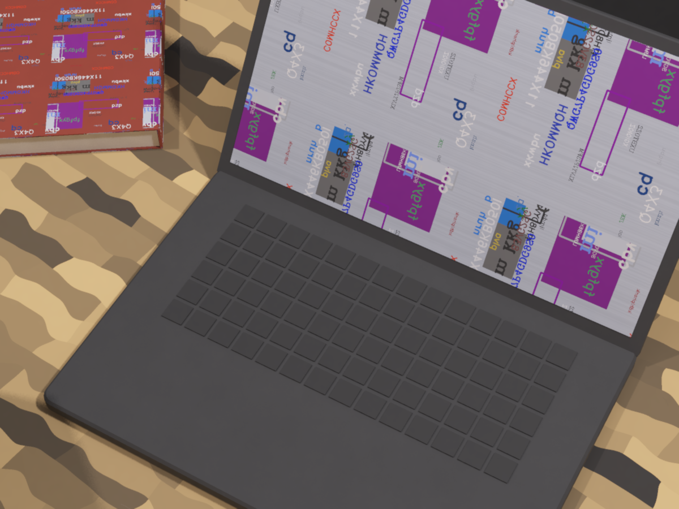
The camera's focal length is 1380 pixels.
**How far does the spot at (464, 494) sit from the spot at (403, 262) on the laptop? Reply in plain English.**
Roughly 183 mm in a straight line.

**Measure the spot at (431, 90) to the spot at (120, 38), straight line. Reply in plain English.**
I'd say 289 mm.

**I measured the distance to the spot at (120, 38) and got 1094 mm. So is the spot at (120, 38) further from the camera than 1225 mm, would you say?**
no

